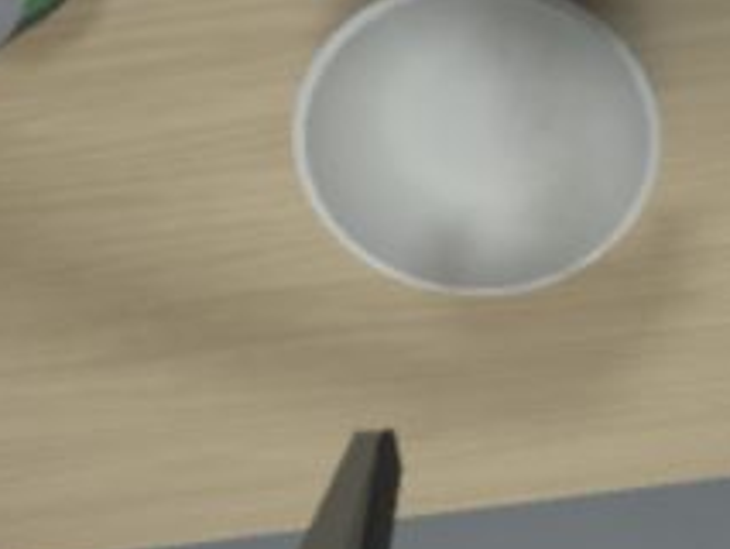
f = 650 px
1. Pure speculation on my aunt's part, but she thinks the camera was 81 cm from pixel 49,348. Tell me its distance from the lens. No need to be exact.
30 cm
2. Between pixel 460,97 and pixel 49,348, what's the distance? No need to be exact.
20 cm
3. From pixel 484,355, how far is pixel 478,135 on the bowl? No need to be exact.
11 cm
